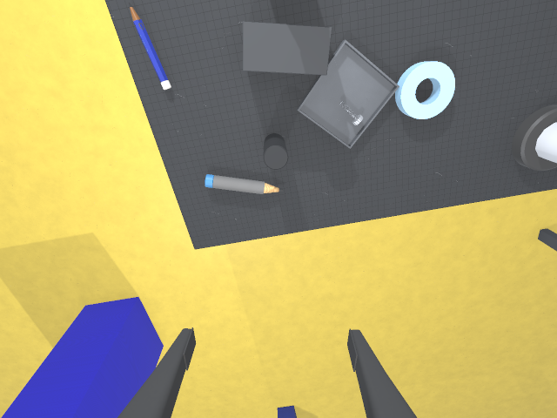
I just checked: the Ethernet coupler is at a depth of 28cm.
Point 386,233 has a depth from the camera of 144cm.
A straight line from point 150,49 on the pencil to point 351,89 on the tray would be 25cm long.
